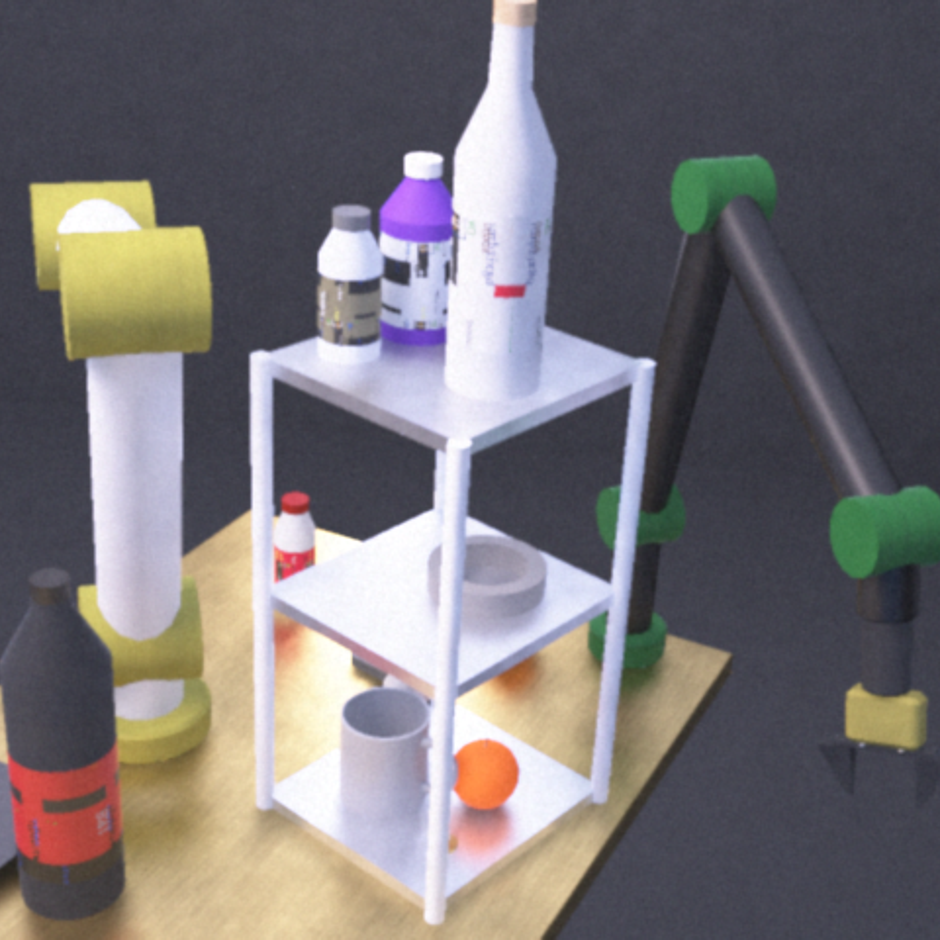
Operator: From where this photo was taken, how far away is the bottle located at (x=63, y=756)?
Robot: 1.26 m, roughly.
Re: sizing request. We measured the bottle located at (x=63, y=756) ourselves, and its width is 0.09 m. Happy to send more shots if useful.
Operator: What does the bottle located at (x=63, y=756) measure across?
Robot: 0.09 m, going by the figure you gave.
